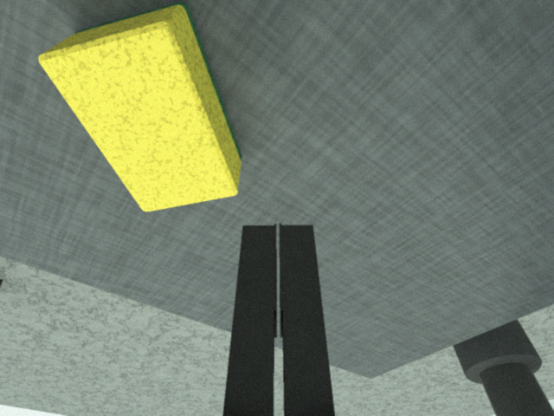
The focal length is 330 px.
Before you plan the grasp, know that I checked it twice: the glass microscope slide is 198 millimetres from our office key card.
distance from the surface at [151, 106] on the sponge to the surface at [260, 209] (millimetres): 118
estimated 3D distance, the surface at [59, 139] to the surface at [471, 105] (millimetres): 252
